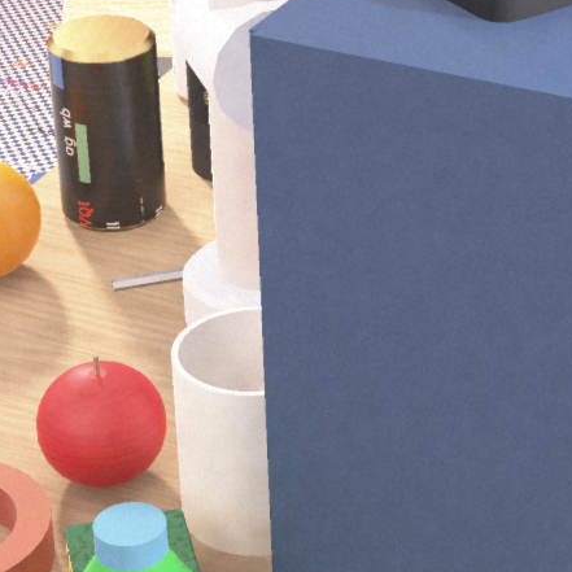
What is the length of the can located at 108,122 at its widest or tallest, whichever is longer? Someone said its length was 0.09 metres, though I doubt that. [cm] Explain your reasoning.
Distance from the camera: about 132.1 cm
Edge pixels: (99, 14), (114, 230)
Apparent size = sqrt((114 - 99)^2 + (230 - 14)^2) = 217 px
Focal length: about 2140 px
Actual size = distance from the camera * apparent size / focal length = 132.1 * 217 / 2140 = 13.4 cm
